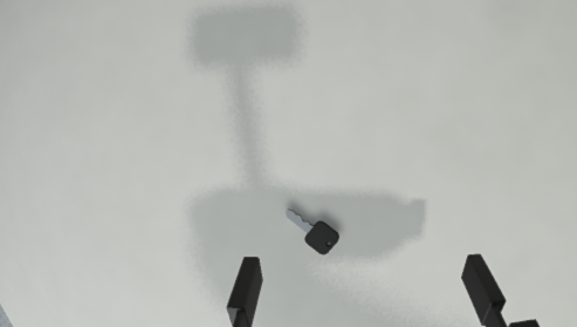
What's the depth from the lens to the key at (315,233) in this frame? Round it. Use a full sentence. The key at (315,233) is at a depth of 9 inches.
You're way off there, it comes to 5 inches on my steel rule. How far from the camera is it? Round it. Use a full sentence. The range from the camera to the key at (315,233) is 5 inches.
